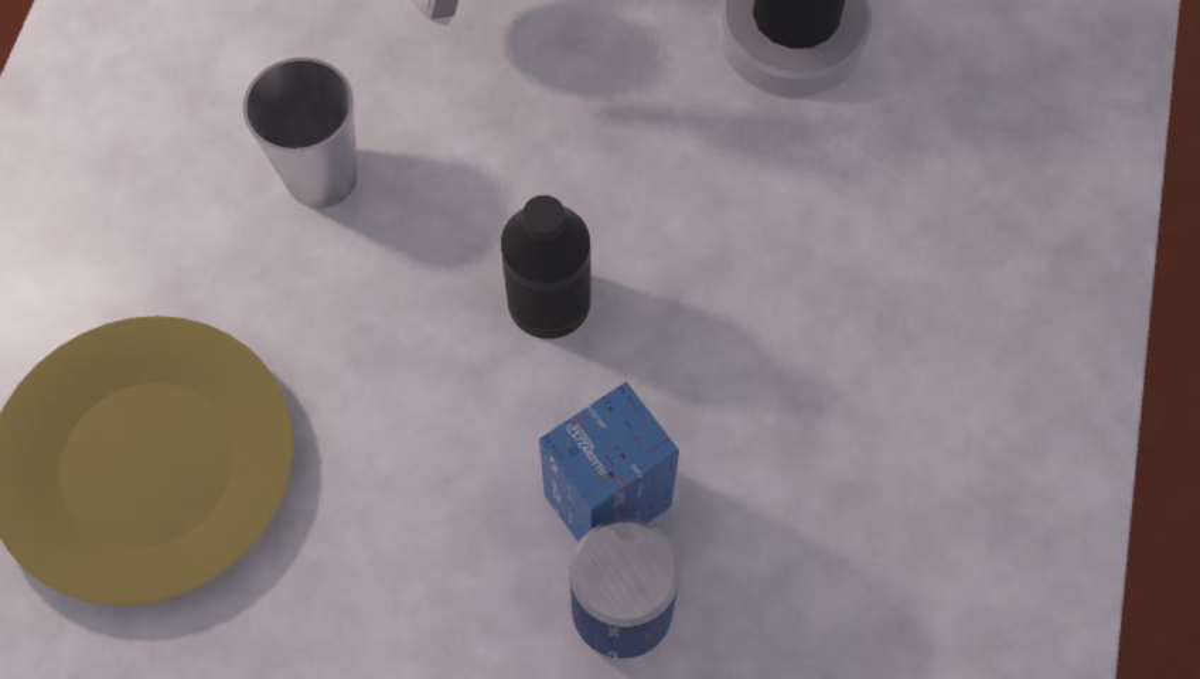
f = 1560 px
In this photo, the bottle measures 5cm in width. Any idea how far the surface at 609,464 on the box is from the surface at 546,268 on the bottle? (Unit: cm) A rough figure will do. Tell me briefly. 13cm
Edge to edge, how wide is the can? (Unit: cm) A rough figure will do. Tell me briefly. 6cm
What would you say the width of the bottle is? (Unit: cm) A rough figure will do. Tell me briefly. 5cm wide.
